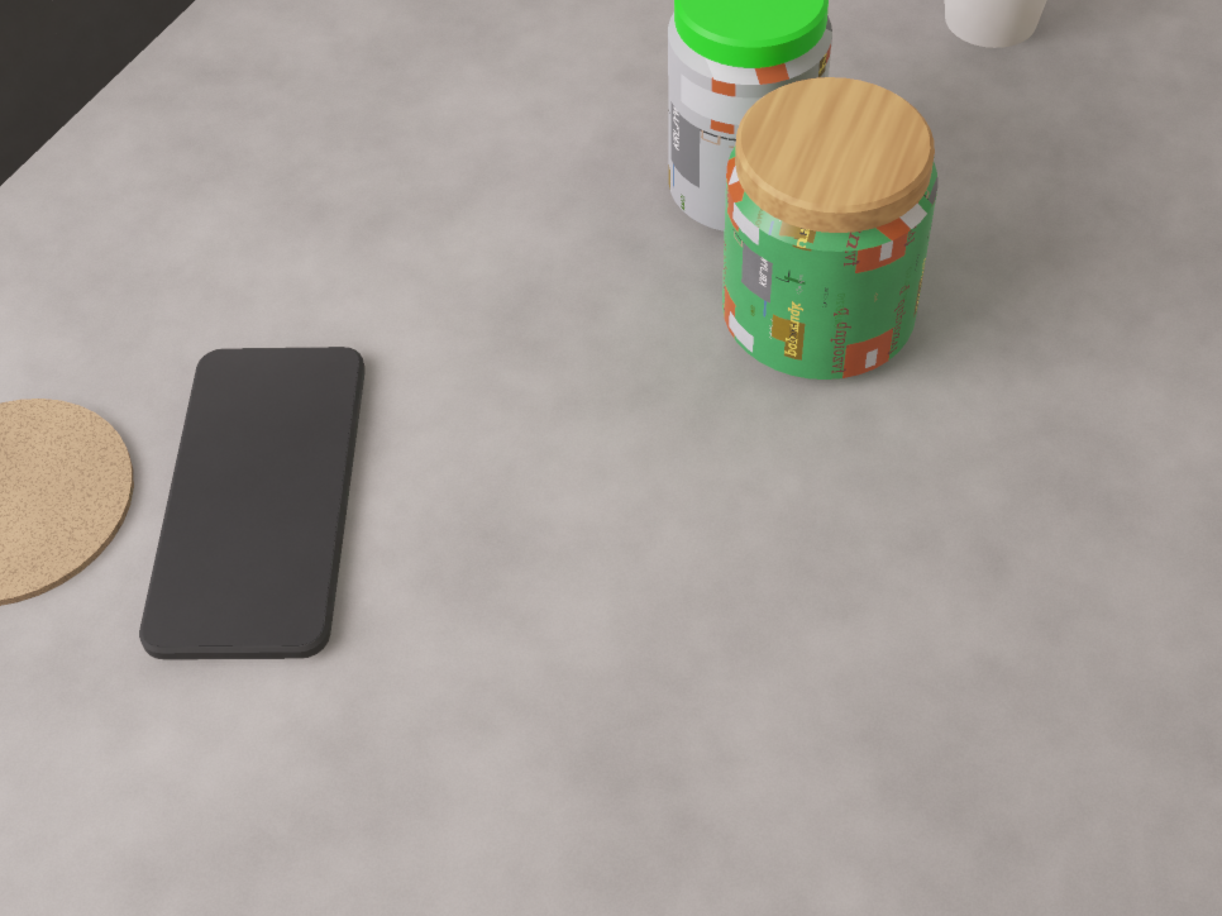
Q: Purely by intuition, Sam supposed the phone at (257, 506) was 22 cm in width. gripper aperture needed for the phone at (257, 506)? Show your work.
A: Depth ≈ 68.4 cm
Edges: (170, 492), (346, 515)
Size in the image = √((346 − 170)² + (515 − 492)²) = 177 px
Focal length ≈ 1660 px
Physical size = depth × size in the image ÷ focal length = 68.4 × 177 ÷ 1660 = 7.3 cm
